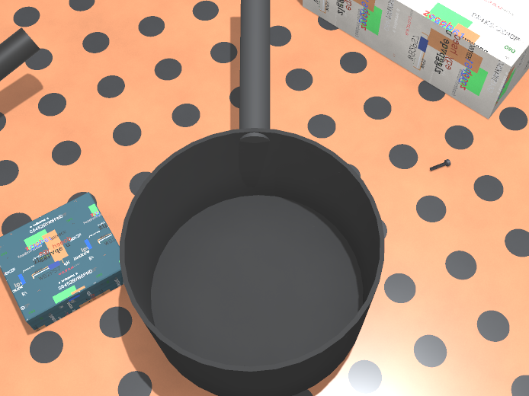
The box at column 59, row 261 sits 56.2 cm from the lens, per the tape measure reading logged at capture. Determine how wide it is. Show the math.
Distance from the camera ~ 56.2 cm (given)
Endpoints: (10, 288), (113, 236)
Size in pixels = sqrt((113 - 10)**2 + (288 - 236)**2) = 115 px
Focal length ~ 750 px
Actual size = distance from the camera * size in pixels / focal length = 56.2 * 115 / 750 = 8.6 cm
